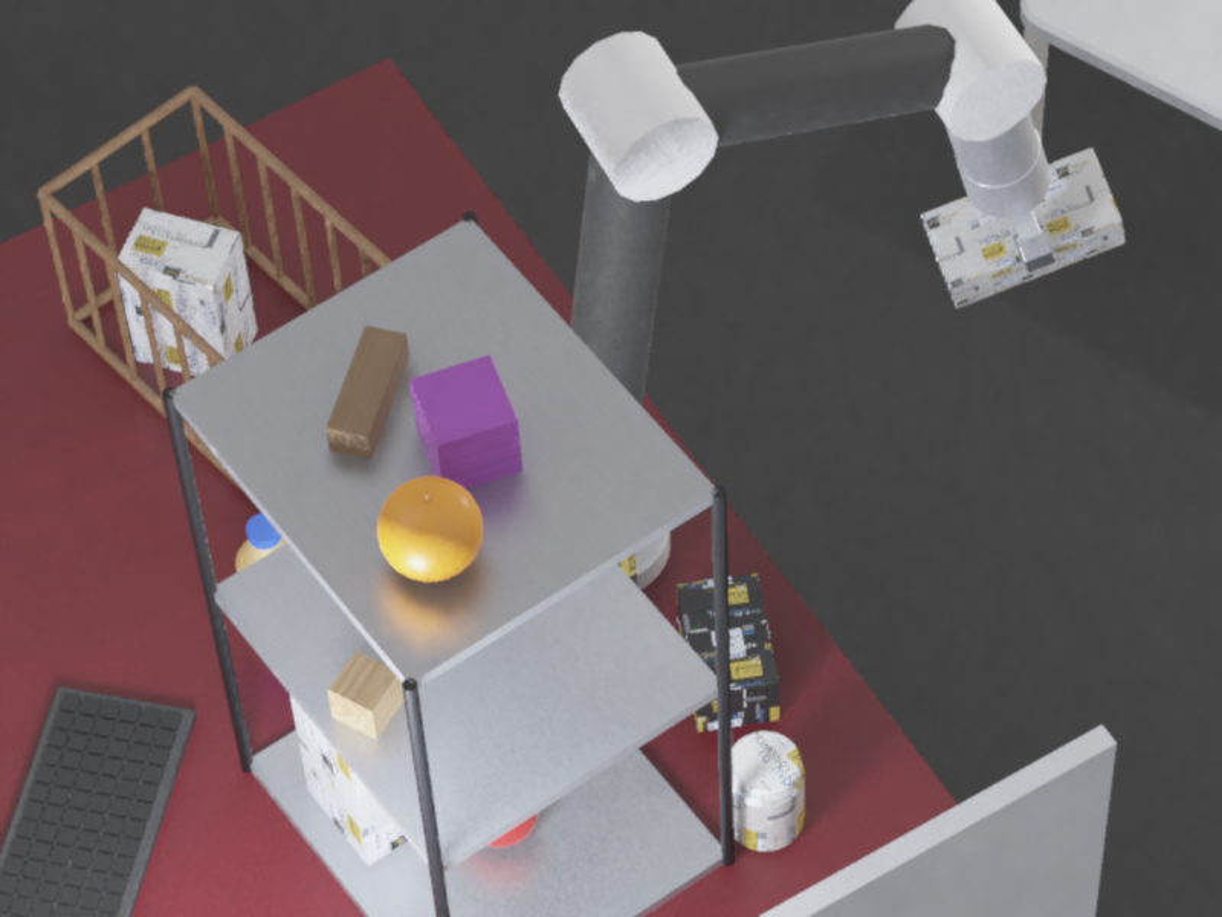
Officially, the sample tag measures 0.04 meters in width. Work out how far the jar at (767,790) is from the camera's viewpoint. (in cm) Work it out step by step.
True span ≈ 6.0 cm
Opposite edges: (733, 791), (802, 791)
Span in pixels = 802 − 733 = 69 px
Focal length ≈ 4160 px
Depth = focal length × true span / span in pixels = 4160 × 6.0 / 69 = 361.7 cm
